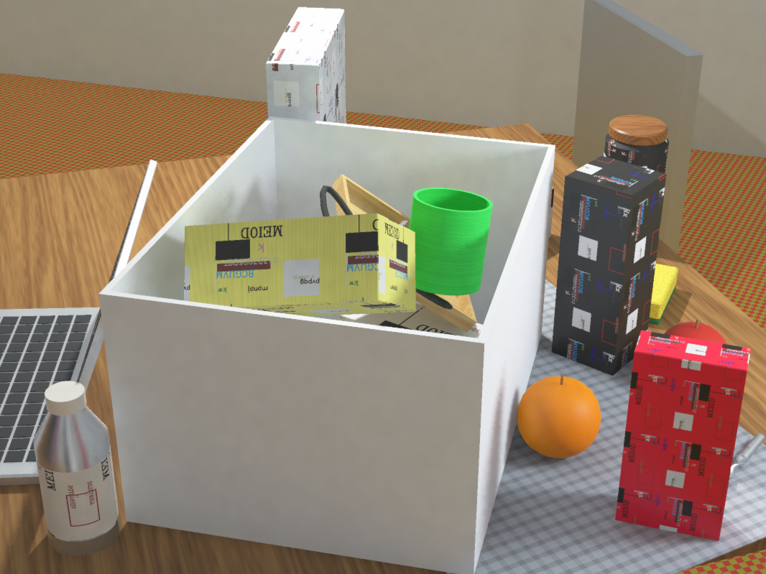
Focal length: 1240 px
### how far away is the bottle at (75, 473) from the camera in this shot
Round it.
0.98m.

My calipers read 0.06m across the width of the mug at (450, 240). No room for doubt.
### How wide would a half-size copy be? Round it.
0.03m.

